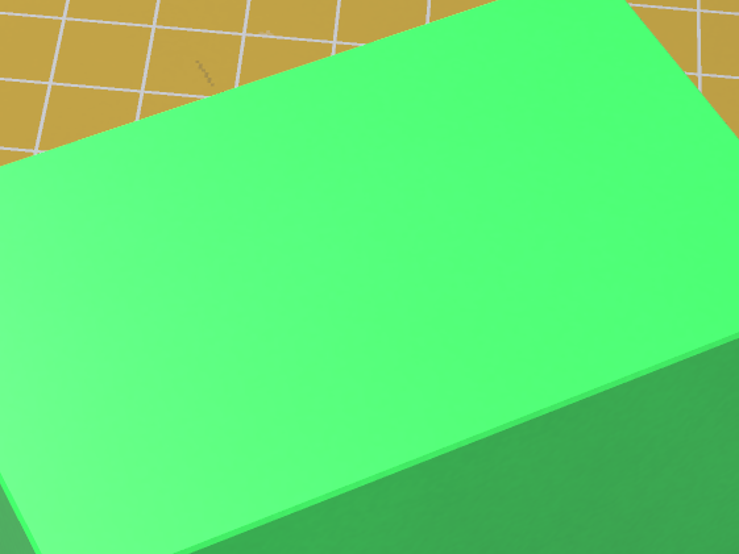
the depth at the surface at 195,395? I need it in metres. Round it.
I'd say 0.19 metres.
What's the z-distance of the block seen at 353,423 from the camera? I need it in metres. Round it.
Estimated at 0.19 metres.
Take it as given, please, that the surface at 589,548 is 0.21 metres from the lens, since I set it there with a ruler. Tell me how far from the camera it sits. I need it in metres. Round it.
That's given as 0.21 metres.
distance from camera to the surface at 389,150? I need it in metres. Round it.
0.21 metres.
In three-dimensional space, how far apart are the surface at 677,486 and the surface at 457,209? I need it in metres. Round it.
I get 0.03 metres.
